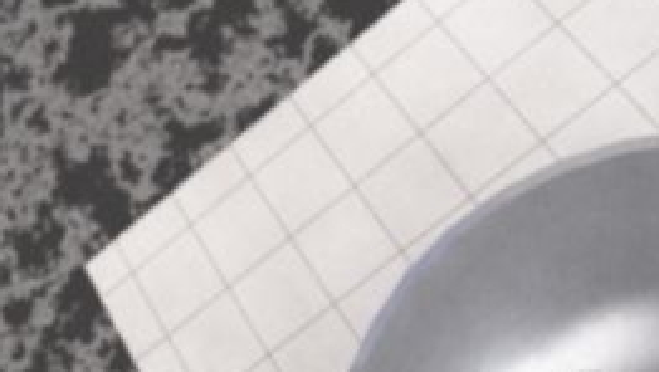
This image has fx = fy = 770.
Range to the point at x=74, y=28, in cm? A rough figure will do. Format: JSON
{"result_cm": 140}

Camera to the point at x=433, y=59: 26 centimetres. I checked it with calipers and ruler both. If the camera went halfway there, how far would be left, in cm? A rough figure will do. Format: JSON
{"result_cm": 13}

